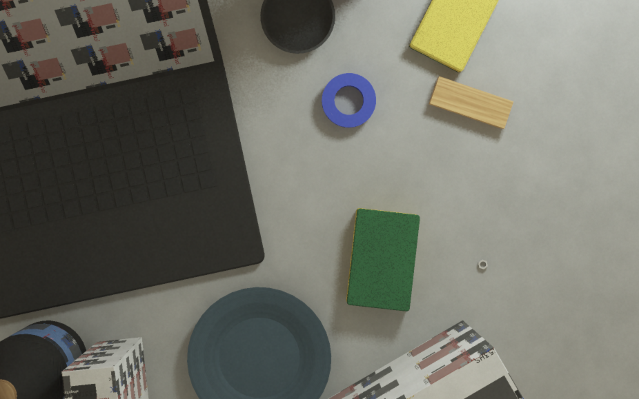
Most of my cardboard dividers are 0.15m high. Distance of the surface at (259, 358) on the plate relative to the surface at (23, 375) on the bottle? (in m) 0.34m
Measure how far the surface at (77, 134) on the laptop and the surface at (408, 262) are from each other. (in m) 0.39m
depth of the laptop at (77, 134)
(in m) 1.82m
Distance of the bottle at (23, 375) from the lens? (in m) 1.57m
